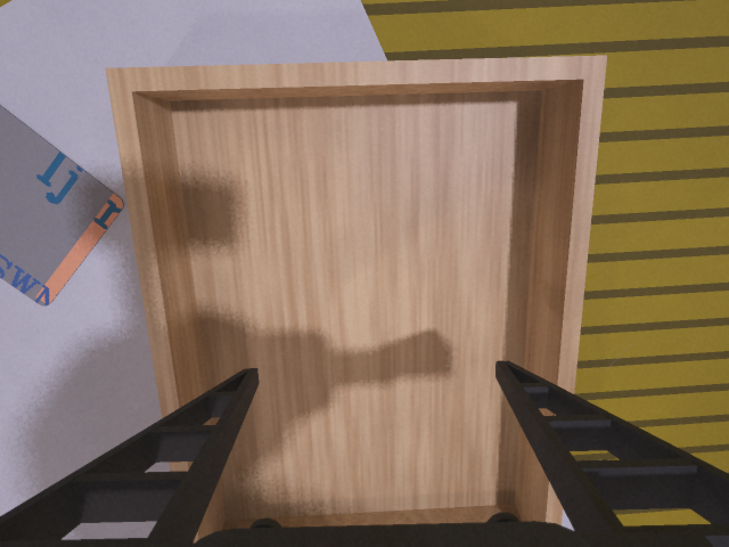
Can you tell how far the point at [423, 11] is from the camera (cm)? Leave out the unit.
16.4
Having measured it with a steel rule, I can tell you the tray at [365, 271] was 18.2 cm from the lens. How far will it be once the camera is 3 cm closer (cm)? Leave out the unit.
15.2
